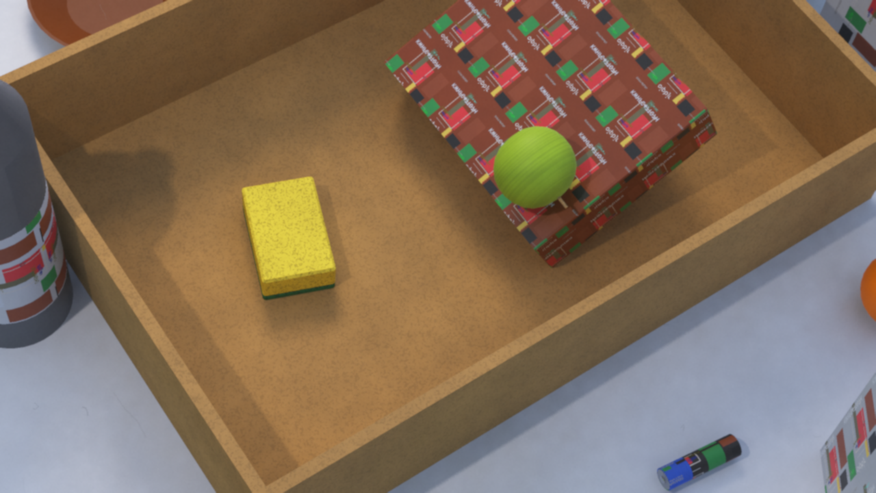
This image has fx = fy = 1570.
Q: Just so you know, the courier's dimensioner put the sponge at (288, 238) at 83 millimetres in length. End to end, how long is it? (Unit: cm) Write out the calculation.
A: Actual span ~ 8.3 cm, as given
There's nothing to calculate: the length is 8.3 cm.
